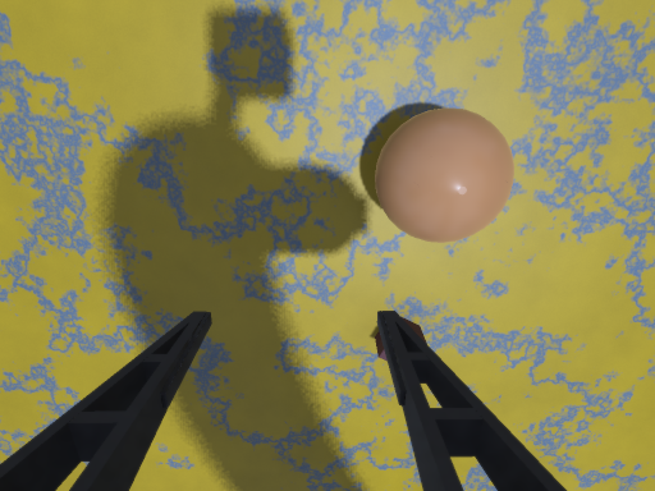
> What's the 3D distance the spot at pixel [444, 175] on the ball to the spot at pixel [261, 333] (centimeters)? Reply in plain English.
A straight line from the spot at pixel [444, 175] on the ball to the spot at pixel [261, 333] would be 17.1 cm long.
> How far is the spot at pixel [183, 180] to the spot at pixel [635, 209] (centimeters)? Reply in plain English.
Going straight from the spot at pixel [183, 180] to the spot at pixel [635, 209] covers 27.9 cm.
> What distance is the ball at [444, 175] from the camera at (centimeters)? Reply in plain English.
In camera coordinates, the ball at [444, 175] has a depth of 14.9 cm.
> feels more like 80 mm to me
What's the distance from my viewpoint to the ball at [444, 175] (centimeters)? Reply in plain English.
The range from the camera to the ball at [444, 175] is 14.9 cm.
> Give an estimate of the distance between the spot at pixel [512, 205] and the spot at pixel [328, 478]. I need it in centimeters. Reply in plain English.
A string stretched from the spot at pixel [512, 205] to the spot at pixel [328, 478] would measure 26.8 cm.
